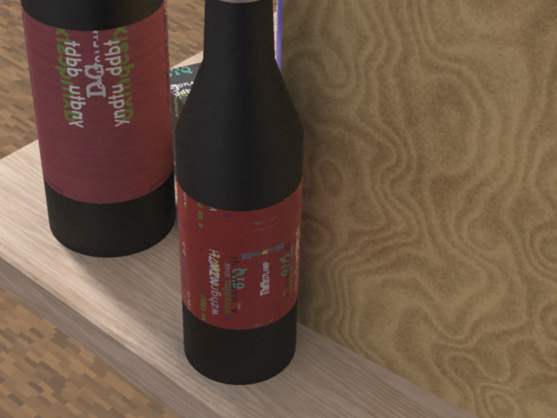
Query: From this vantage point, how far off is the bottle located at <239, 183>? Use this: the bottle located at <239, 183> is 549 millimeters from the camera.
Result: 549 millimeters
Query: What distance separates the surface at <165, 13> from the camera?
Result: Around 643 millimeters
